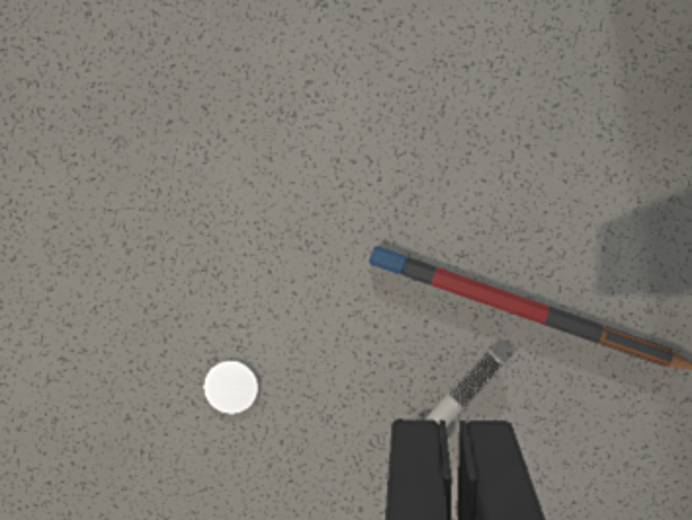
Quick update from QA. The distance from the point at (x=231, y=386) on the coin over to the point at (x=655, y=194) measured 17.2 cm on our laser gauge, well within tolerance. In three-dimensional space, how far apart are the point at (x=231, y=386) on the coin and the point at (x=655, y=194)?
Using the given value, 17.2 cm.
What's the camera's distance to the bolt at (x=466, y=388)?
Depth: 24.1 cm.
